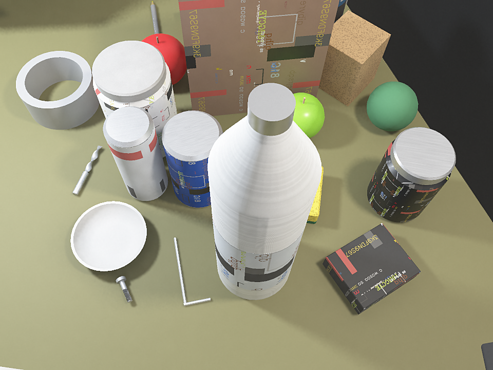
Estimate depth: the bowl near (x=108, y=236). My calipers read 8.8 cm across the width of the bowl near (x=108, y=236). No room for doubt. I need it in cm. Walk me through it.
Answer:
Actual size = 8.8 cm (from the question)
Endpoints: (81, 263), (135, 208)
Size in pixels = √((135 − 81)² + (263 − 208)²) = 77 px
Focal length ≈ 480 px
Distance = focal length × actual size ÷ size in pixels = 480 × 8.8 ÷ 77 = 54.9 cm
